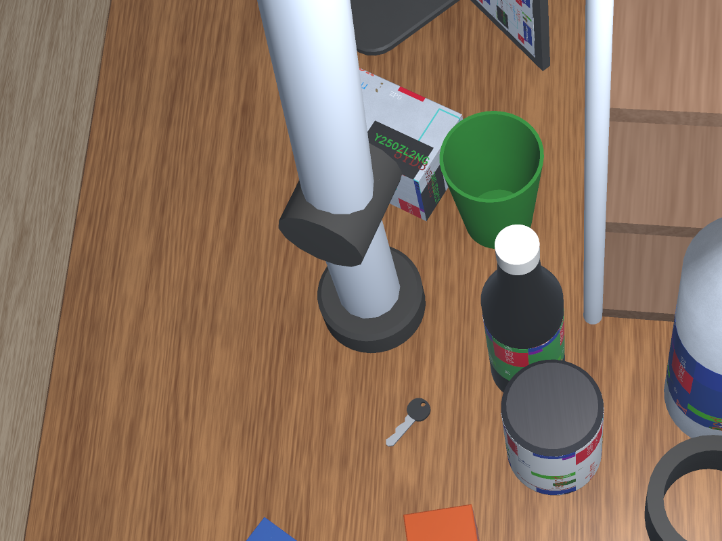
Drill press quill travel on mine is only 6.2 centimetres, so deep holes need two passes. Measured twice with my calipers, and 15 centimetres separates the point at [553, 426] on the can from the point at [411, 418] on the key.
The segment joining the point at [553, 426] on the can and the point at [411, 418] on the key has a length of 15 centimetres.
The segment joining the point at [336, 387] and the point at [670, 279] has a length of 26.2 centimetres.
